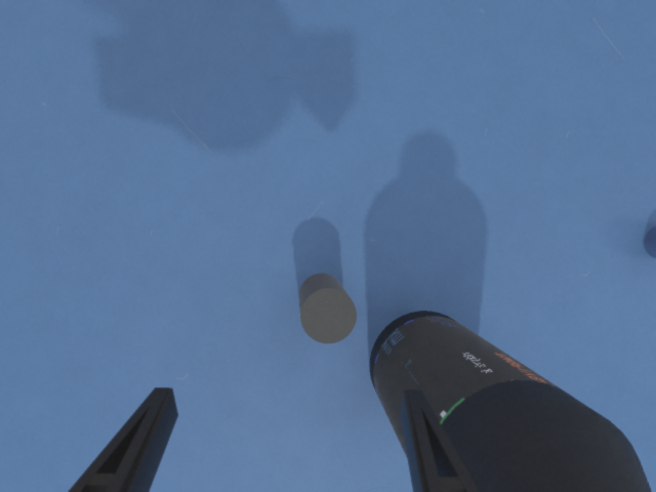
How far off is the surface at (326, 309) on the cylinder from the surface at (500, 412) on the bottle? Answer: About 9.5 centimetres apart.
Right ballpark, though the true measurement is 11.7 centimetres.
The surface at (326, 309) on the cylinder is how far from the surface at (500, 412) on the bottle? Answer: It comes to 11.7 centimetres.
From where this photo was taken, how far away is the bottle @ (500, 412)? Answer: That's 17.5 centimetres.
